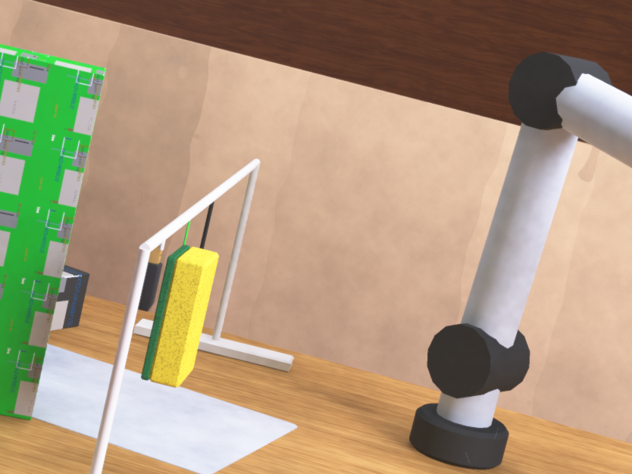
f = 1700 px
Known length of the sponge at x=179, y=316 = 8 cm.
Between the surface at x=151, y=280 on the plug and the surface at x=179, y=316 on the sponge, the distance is 5 cm.
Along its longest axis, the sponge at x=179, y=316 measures 8 cm.
